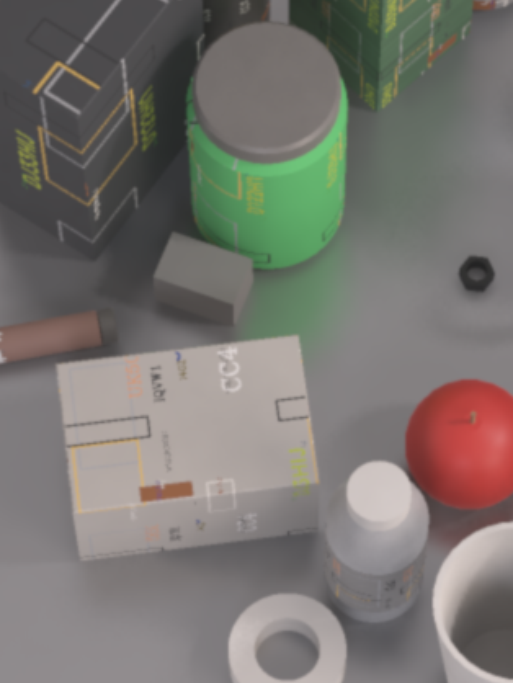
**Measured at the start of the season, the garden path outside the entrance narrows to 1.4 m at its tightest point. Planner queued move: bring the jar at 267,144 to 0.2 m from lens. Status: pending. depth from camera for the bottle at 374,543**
1.62 m

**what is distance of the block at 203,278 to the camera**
1.75 m

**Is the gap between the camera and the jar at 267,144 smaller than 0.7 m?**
No

